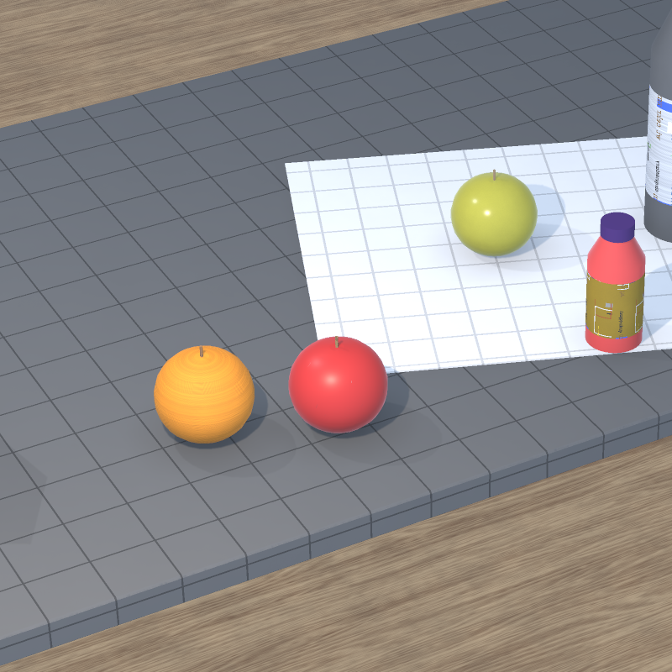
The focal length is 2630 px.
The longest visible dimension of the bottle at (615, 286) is 0.4 ft.
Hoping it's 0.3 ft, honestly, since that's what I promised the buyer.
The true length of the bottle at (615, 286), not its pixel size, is 0.4 ft.
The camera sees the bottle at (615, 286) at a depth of 7.5 ft.
